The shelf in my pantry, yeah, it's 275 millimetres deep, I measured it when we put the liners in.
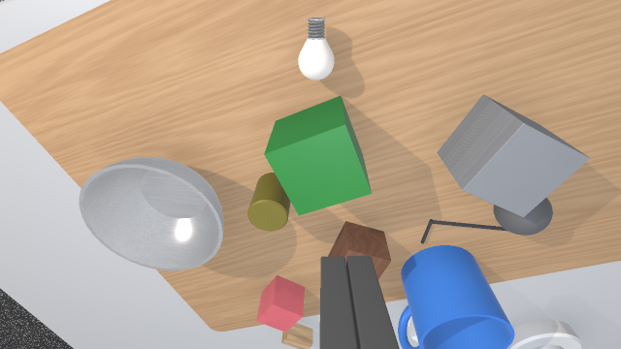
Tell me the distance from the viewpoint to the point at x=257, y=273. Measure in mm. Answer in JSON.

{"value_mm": 356}

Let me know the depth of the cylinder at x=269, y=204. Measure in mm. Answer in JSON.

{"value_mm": 243}

